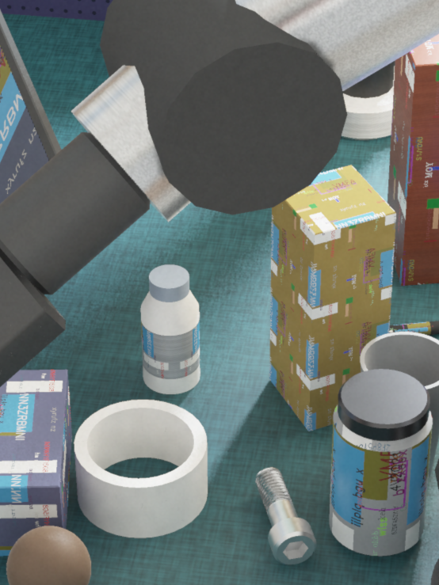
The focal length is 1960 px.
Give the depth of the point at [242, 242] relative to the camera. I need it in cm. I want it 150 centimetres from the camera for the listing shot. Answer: 166.3 cm or so.
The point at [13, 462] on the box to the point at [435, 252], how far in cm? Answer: approx 43.1 cm
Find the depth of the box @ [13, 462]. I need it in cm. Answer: The box @ [13, 462] sits about 134.4 cm away.
